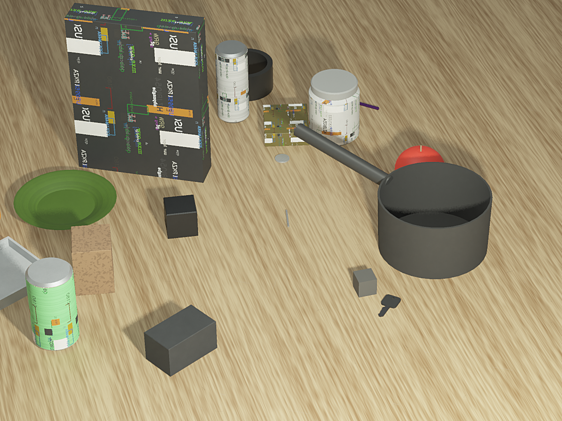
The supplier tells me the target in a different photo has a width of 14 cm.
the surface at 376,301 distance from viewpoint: 264 cm.
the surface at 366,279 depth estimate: 263 cm.
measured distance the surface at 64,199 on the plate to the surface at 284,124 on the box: 39 cm.
